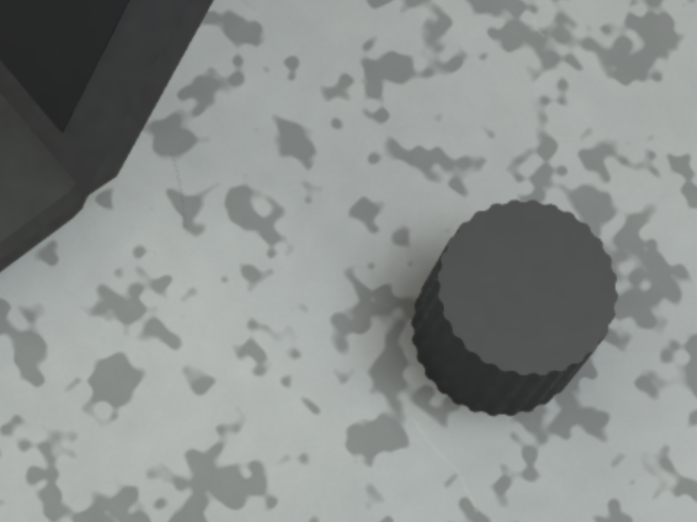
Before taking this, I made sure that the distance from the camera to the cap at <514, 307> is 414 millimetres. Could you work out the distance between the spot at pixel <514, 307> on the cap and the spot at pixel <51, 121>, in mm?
67 millimetres
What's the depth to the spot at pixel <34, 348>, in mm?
427 millimetres
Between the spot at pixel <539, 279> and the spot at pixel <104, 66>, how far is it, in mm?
66 millimetres
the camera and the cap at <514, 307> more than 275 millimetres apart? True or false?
True
